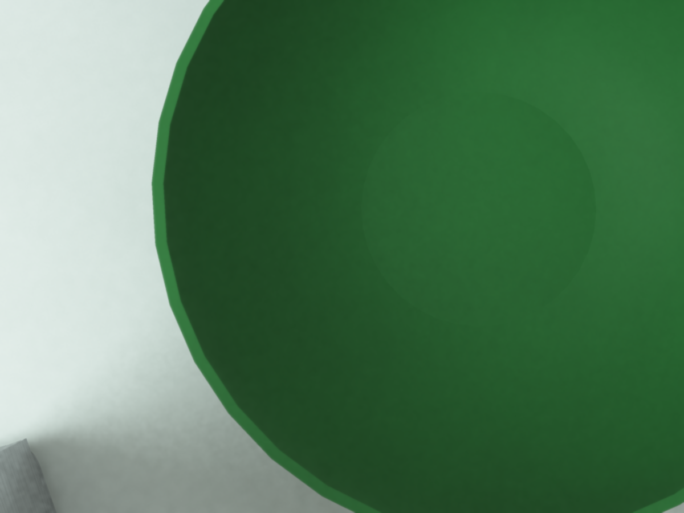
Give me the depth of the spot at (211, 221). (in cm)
32.2 cm
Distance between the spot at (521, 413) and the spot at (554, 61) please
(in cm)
10.8 cm
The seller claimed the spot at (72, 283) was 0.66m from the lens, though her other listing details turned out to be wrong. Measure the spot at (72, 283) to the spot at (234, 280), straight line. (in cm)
6.3 cm
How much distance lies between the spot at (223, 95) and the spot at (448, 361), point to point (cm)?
10.6 cm
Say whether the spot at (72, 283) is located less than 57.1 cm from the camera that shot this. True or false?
true
